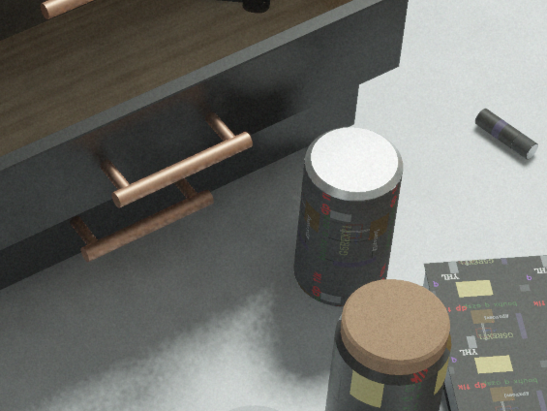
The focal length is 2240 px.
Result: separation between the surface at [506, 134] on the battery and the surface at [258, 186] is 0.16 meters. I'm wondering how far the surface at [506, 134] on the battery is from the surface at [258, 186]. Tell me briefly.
It comes to 0.16 meters.
